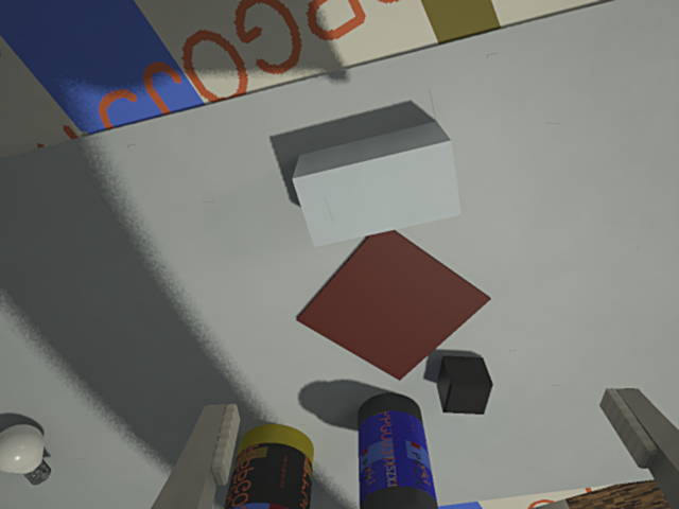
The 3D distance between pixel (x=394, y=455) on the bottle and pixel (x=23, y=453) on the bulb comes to 9.5 inches.
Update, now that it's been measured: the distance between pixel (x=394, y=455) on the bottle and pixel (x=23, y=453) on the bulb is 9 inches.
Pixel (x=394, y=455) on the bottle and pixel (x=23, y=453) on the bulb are 9 inches apart.
